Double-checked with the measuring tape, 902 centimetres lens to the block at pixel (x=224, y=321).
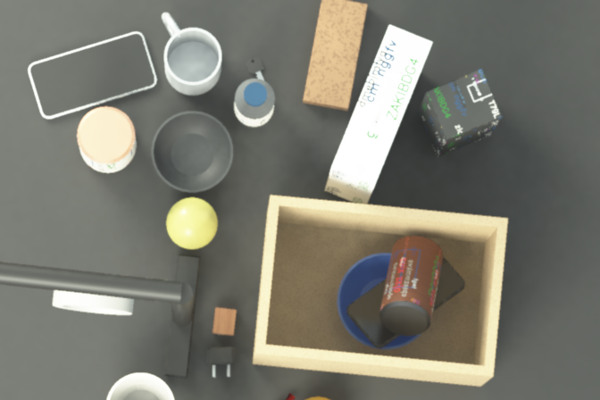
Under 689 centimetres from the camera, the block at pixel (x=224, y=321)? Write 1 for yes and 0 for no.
0
